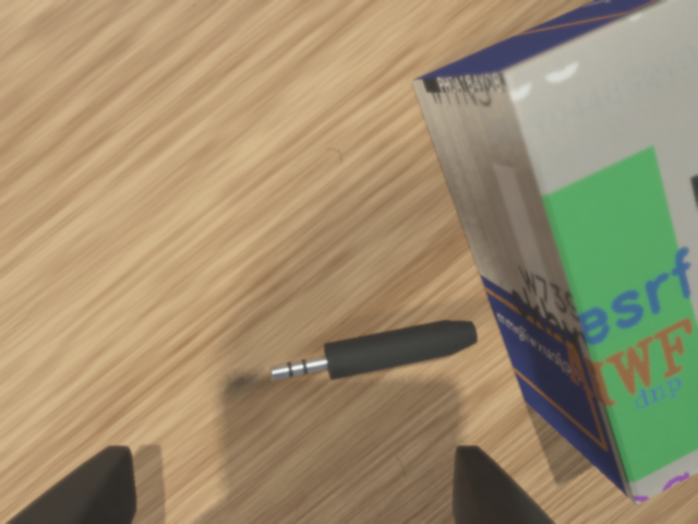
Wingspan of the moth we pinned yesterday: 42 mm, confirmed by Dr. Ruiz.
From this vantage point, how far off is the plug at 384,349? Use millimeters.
It's roughly 154 mm from the lens.
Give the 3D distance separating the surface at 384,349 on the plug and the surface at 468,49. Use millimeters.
Roughly 73 mm in a straight line.
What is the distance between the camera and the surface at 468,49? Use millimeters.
The surface at 468,49 sits about 150 mm away.
